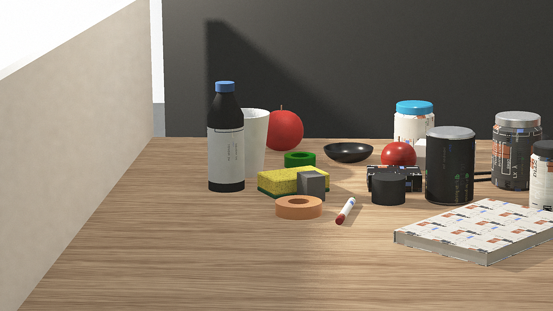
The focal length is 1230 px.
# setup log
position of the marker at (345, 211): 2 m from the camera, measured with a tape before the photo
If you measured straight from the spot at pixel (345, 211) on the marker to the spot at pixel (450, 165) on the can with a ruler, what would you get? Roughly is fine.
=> about 0.2 m
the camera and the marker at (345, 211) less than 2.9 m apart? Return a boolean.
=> true
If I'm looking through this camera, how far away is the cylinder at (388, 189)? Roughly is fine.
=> about 2.1 m
